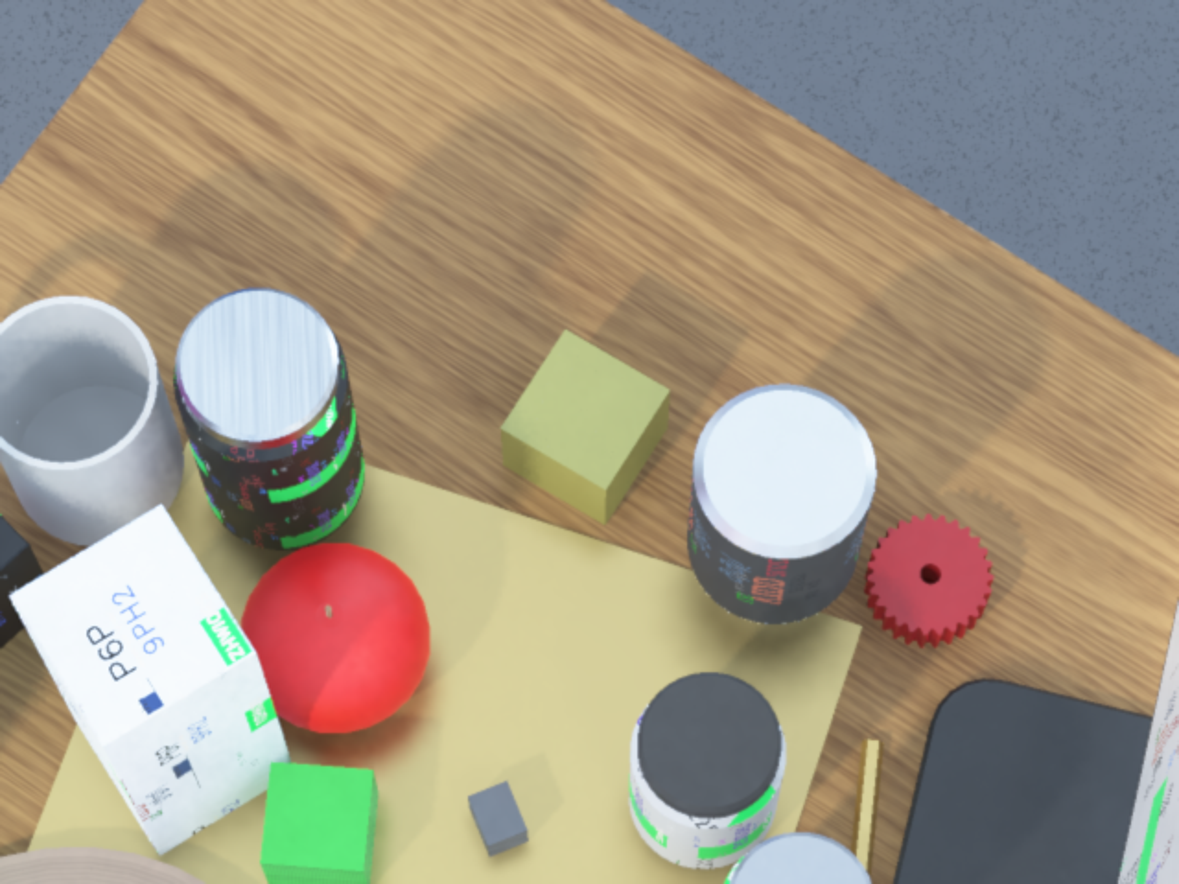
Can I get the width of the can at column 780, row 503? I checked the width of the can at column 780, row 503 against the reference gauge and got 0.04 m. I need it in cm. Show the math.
Real size = 4.0 cm (from the question)
There's nothing to calculate: the width is 4.0 cm.
